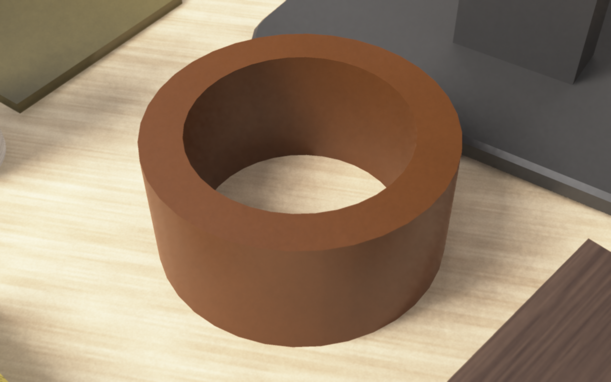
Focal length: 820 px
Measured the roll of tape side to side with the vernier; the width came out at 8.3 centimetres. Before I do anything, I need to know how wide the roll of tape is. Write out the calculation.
Actual size = 8.3 cm (as stated)
There's nothing to calculate: the width is 8.3 cm.
